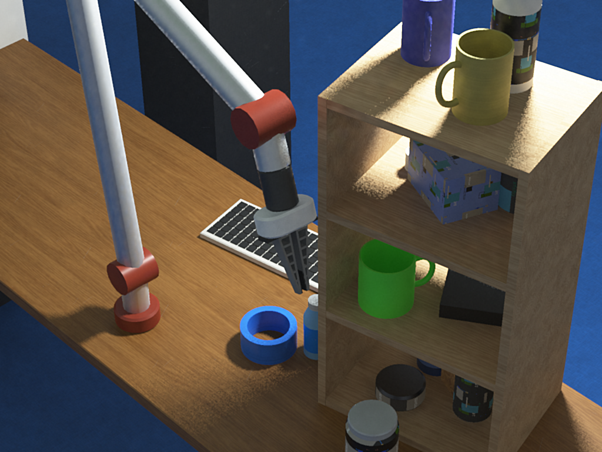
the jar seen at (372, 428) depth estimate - 7.3 feet
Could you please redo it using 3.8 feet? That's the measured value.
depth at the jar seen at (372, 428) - 3.8 feet
